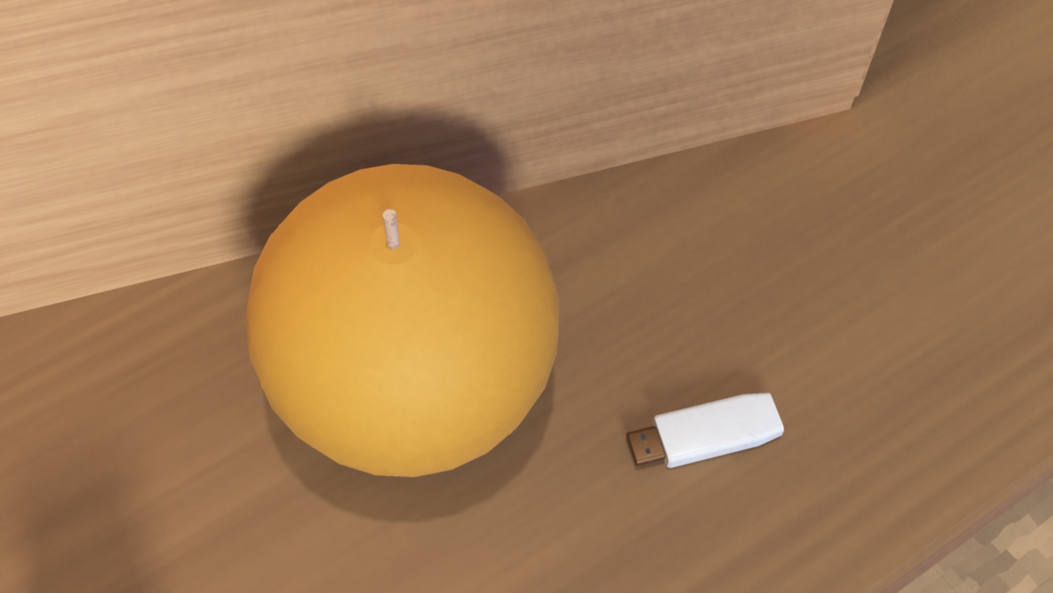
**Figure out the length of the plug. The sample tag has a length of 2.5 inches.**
Approx. 1.4 inches

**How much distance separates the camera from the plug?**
Approx. 11.6 inches

